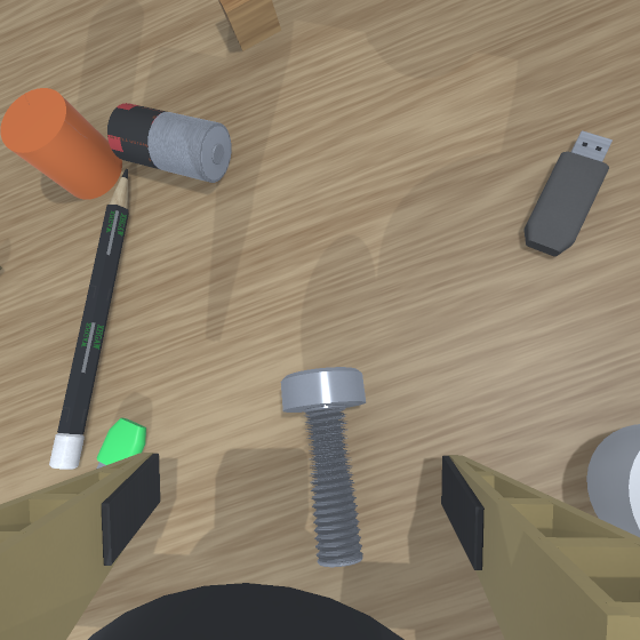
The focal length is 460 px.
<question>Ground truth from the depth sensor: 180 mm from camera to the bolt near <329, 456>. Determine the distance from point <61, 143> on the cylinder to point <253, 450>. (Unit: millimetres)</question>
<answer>Straight line: 177 mm.</answer>
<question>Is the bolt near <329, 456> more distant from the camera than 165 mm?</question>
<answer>yes</answer>
